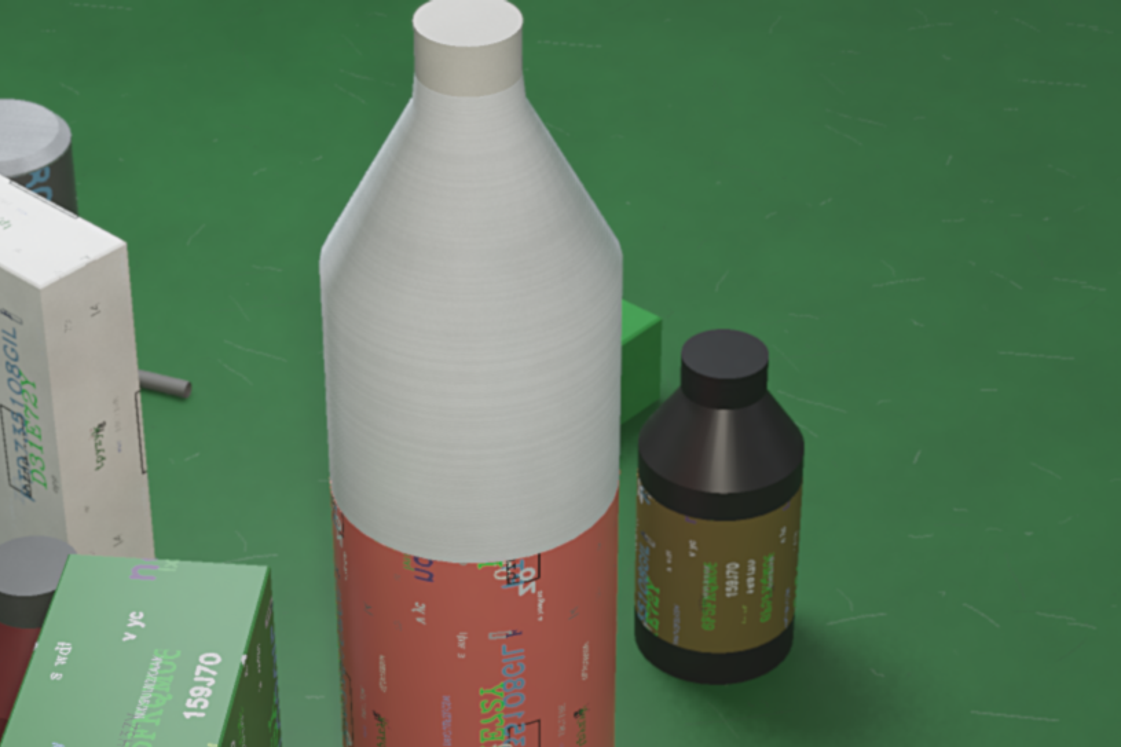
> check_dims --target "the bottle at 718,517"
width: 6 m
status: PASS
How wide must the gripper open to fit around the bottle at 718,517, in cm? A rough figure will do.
I think there's been a mix-up: it looks like 6cm, not 6 m.

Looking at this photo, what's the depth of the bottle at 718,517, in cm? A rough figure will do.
109cm.

